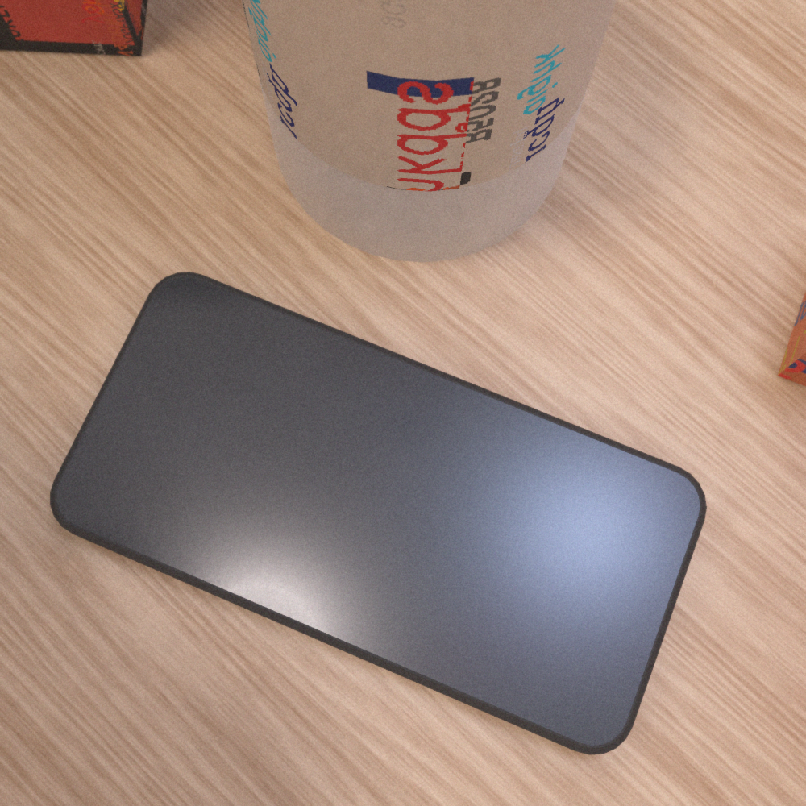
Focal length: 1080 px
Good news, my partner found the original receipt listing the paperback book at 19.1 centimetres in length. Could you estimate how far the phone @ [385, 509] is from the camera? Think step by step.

True span ≈ 14.0 cm
Opposite edges: (103, 384), (666, 626)
Span in the image = √((666 - 103)² + (626 - 384)²) = 613 px
Distance = focal length · true span / span in the image = 1080 · 14.0 / 613 = 24.7 cm
